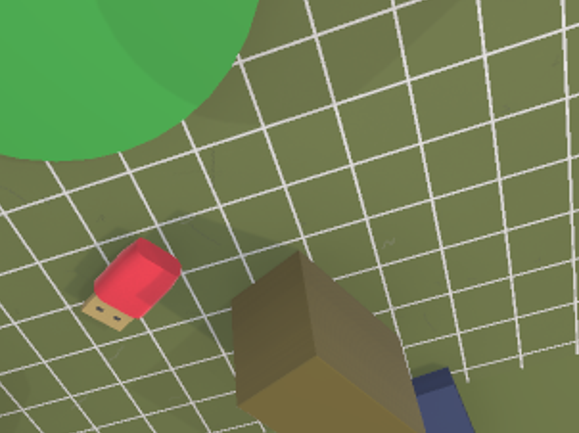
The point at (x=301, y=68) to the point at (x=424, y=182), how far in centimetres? around 4.9 cm
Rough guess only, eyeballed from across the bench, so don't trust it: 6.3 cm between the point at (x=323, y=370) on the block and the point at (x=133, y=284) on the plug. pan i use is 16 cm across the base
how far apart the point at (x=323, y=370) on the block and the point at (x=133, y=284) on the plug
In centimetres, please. around 6.1 cm
